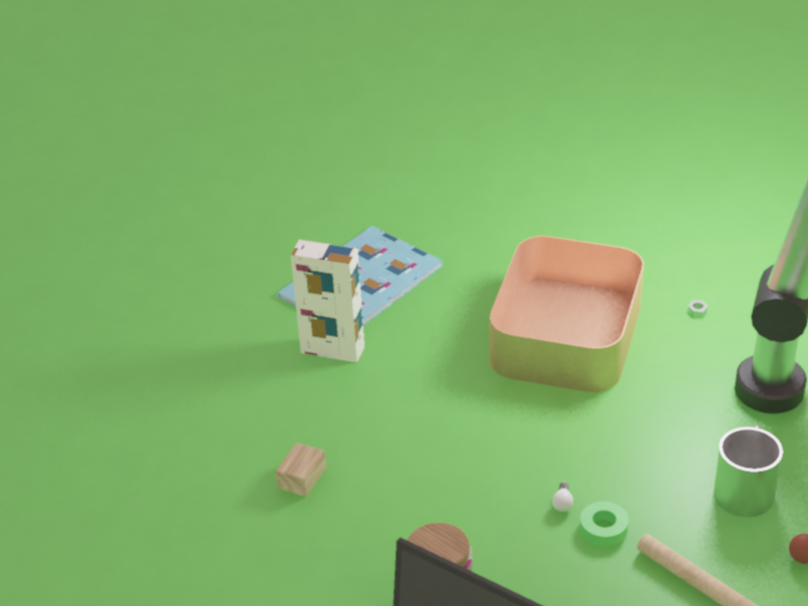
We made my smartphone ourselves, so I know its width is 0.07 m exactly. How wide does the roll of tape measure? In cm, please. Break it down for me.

Depth ≈ 213.1 cm
Edges: (580, 524), (627, 524)
Size in the image = 627 - 580 = 47 px
Focal length ≈ 1610 px
Physical size = depth * size in the image / focal length = 213.1 * 47 / 1610 = 6.2 cm
